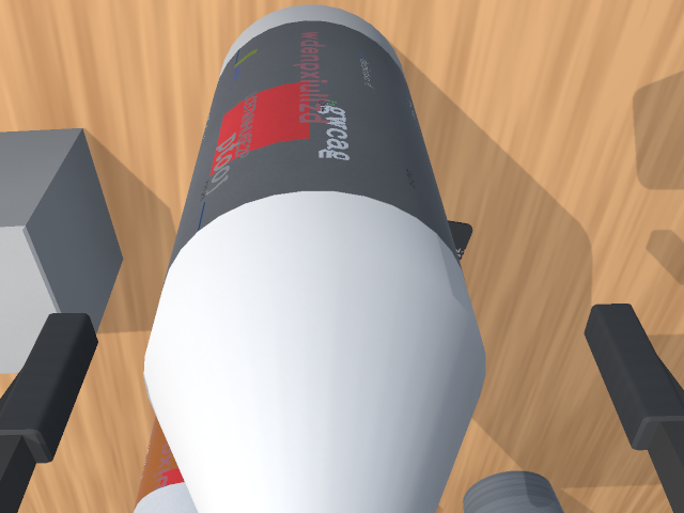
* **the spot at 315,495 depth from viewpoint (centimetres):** 9
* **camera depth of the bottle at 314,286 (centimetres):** 10
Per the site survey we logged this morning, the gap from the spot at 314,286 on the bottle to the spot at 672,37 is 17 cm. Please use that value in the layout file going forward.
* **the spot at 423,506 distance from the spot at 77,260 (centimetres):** 15
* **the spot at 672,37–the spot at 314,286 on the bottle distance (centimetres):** 17
